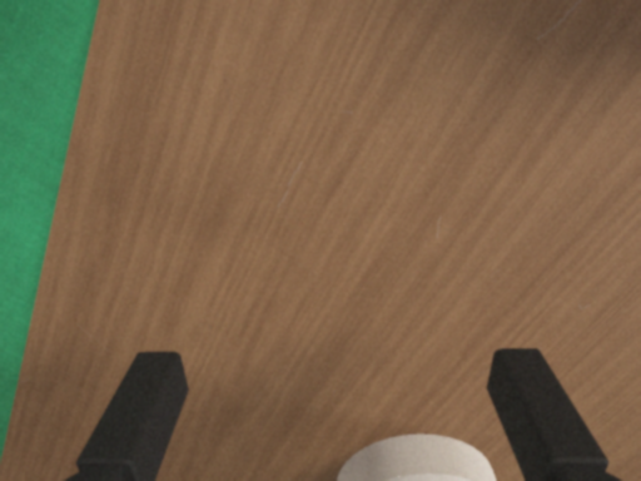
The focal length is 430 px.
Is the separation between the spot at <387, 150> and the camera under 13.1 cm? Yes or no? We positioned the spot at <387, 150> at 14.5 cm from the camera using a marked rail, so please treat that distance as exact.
no
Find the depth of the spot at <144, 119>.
14.1 cm
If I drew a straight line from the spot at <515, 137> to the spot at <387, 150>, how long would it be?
4.2 cm
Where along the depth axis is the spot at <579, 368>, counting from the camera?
19 cm
